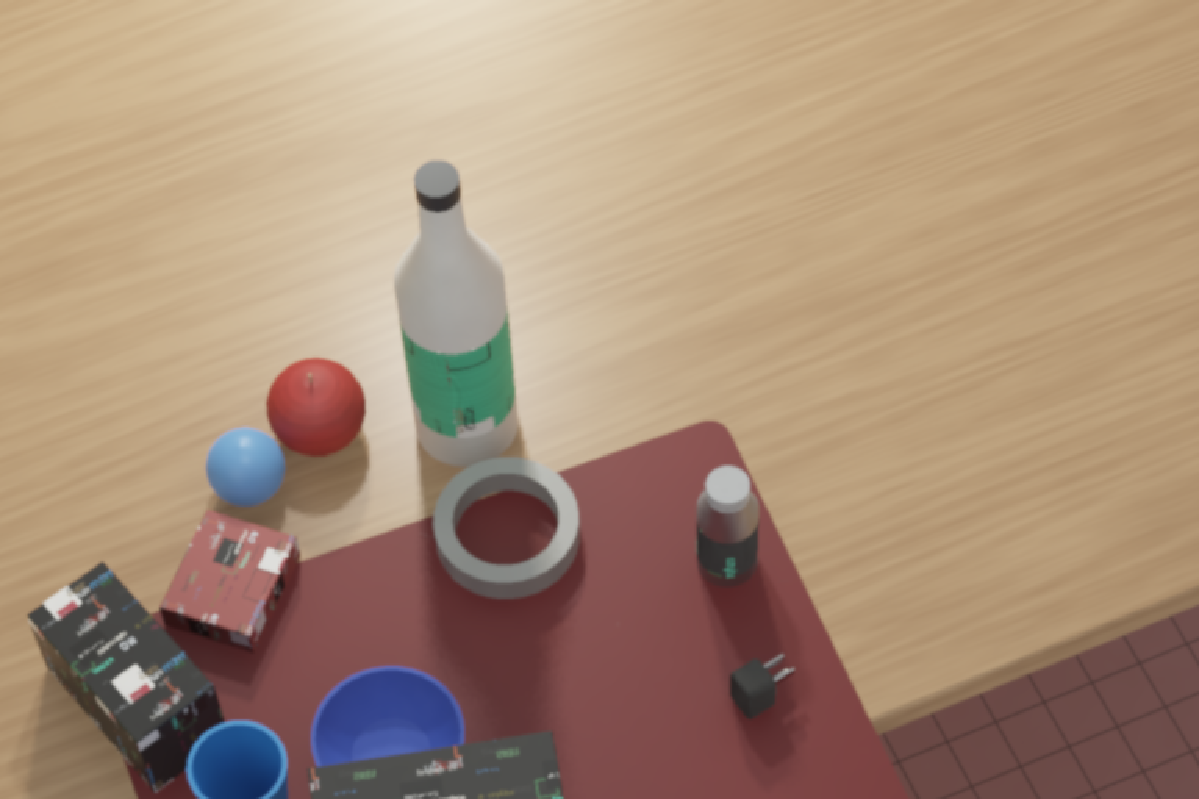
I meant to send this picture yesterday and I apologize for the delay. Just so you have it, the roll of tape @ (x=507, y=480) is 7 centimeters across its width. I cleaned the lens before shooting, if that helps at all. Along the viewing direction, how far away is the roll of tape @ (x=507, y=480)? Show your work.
True size = 7.0 cm (from the question)
Edges: (435, 527), (579, 527)
Size in the image = 579 - 435 = 144 px
Focal length ~ 3140 px
Distance from the camera = focal length * true size / size in the image = 3140 * 7.0 / 144 = 152.6 cm
